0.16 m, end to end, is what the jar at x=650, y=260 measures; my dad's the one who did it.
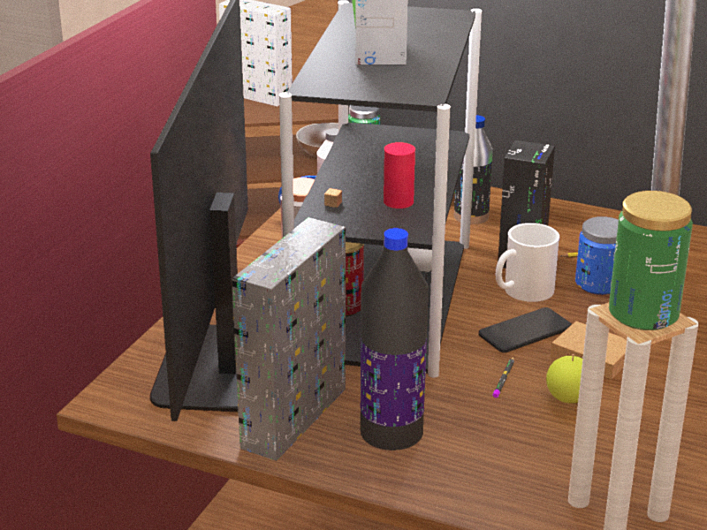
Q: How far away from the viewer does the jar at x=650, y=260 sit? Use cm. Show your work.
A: Real size = 16.0 cm (your figure)
Edges: (642, 330), (659, 192)
Size in the image = √((659 - 642)² + (330 - 192)²) = 139 px
Focal length ≈ 1320 px
Depth = focal length · real size / size in the image = 1320 · 16.0 / 139 = 151.9 cm
